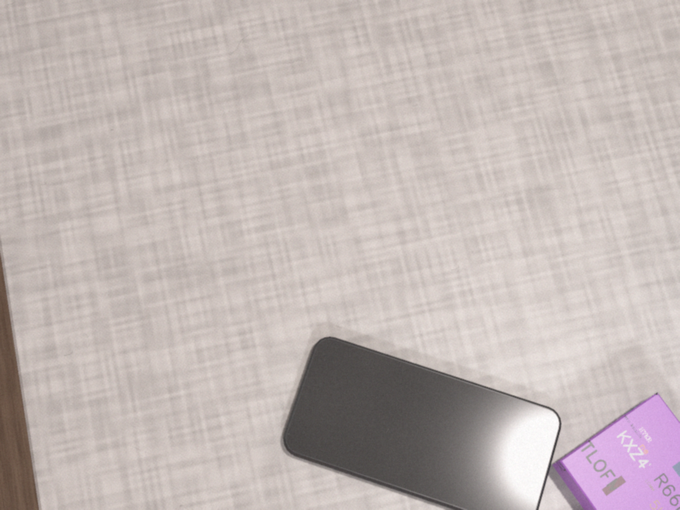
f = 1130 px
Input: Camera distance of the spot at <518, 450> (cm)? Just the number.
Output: 64
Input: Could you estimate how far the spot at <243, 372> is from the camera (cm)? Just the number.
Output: 66.2
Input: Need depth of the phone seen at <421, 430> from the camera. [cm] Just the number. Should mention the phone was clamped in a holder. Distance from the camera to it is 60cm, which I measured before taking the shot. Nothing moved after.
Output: 60
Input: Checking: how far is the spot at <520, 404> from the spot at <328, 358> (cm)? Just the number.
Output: 10.6
